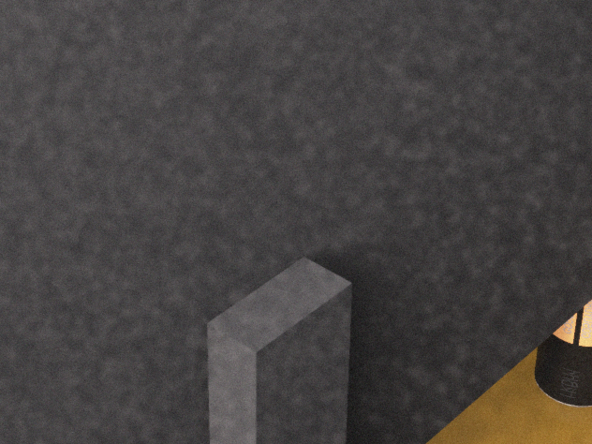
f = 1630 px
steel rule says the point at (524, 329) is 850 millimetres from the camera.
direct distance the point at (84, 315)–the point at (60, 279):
23 millimetres
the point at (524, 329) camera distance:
850 millimetres
